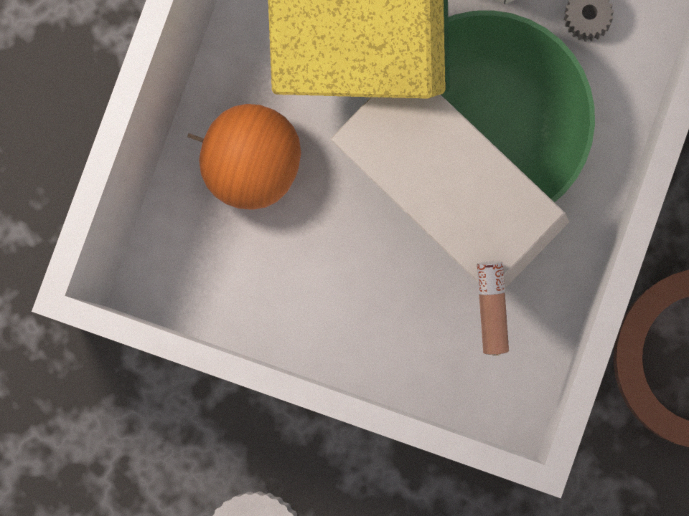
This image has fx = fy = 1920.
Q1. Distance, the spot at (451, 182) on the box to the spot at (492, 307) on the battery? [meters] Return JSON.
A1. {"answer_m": 0.076}

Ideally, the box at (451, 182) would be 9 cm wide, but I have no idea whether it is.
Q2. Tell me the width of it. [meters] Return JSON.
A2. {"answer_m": 0.061}

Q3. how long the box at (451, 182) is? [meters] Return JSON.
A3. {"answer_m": 0.129}

